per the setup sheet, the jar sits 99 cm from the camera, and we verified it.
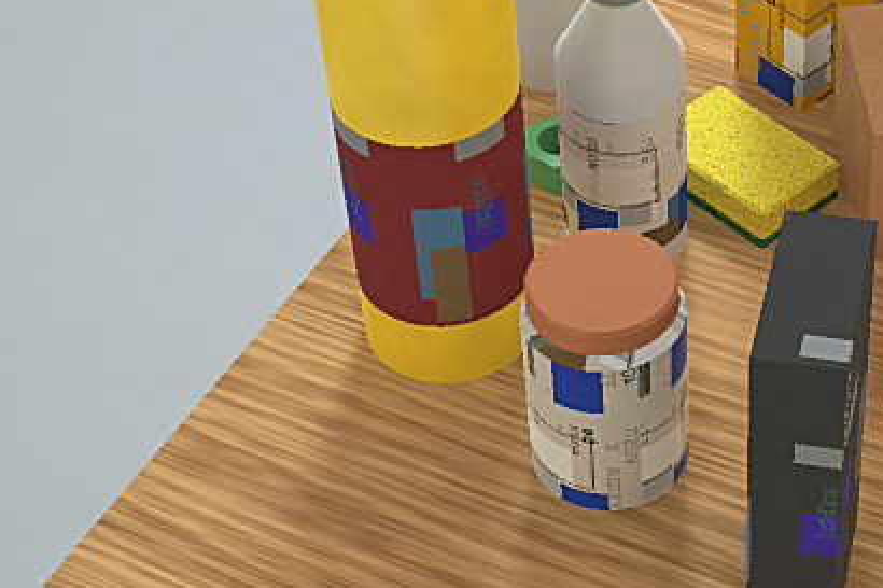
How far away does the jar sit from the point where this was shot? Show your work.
Depth ≈ 99.0 cm (given)
There's nothing to calculate: the depth is 99.0 cm.
